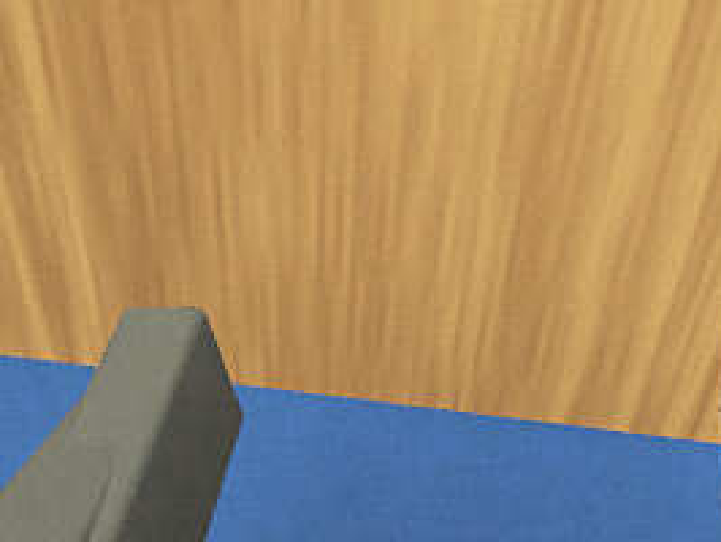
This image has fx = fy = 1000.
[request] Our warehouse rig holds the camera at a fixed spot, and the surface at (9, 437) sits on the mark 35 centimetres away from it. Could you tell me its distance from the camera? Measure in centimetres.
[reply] 35 centimetres
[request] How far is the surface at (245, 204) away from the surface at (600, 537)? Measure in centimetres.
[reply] 17.7 centimetres
